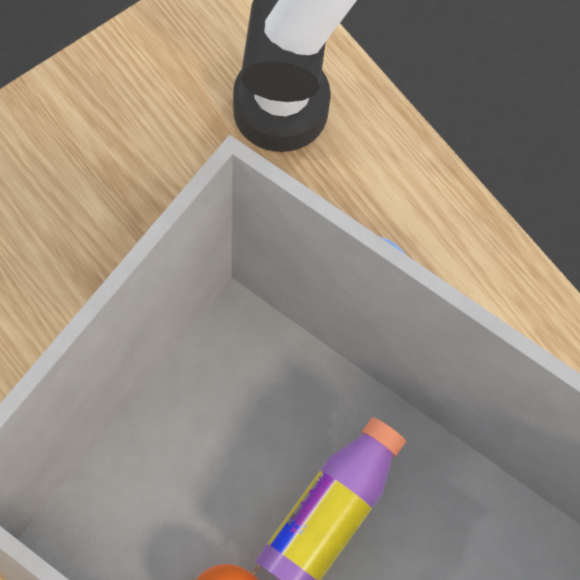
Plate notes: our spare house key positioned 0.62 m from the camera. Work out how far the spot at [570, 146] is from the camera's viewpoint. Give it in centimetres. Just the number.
226.7

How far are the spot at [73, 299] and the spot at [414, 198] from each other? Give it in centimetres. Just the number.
28.7

